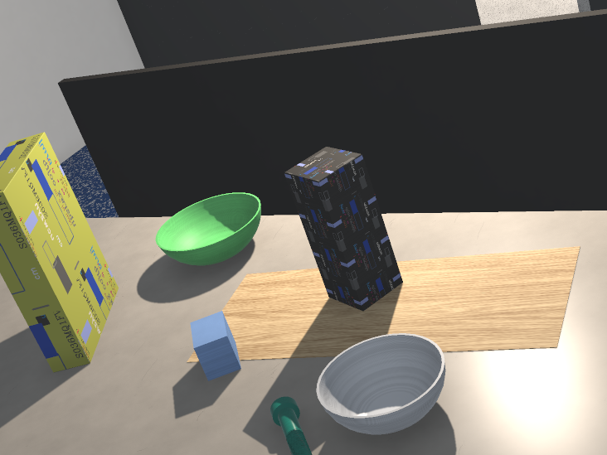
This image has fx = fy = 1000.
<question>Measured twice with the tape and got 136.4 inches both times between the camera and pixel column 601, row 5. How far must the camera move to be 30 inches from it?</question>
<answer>106.4 inches.</answer>
